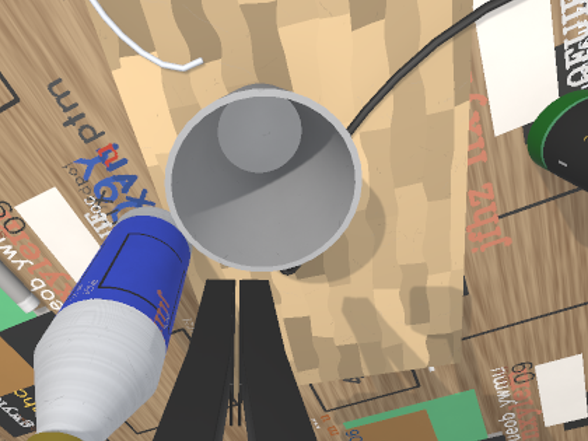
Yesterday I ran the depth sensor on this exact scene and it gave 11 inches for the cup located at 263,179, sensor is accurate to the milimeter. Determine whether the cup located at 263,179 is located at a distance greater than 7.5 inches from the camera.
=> Yes.
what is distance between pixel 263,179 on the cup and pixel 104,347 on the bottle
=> 6 inches.
